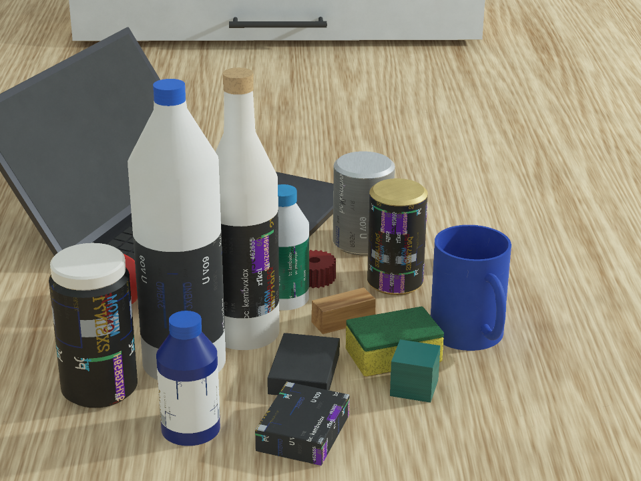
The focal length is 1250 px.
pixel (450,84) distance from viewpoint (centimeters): 204
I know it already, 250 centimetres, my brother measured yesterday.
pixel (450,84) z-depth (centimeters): 250
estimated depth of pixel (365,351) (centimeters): 157
